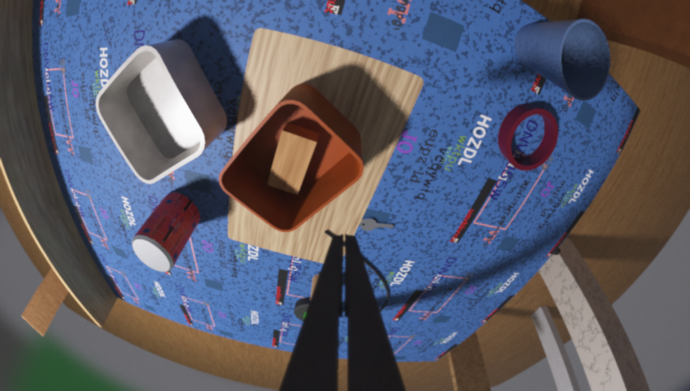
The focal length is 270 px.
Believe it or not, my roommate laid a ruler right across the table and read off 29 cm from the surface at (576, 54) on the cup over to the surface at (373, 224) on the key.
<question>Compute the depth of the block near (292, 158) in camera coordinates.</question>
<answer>approx. 24 cm</answer>
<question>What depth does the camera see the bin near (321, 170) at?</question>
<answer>approx. 27.2 cm</answer>
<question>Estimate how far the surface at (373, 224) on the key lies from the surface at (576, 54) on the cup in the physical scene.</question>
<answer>29 cm</answer>
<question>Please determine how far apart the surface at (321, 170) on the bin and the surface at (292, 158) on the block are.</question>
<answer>approx. 4.1 cm</answer>
